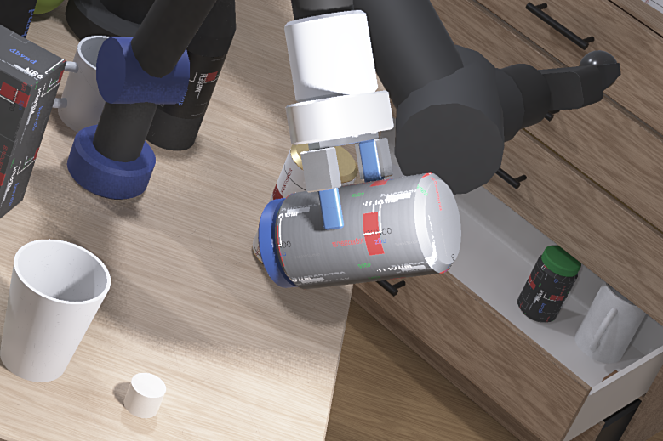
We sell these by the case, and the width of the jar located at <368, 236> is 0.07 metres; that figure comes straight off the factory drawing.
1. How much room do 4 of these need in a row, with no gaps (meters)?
0.28
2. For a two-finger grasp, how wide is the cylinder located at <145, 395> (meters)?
0.03
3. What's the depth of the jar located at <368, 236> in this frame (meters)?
1.39
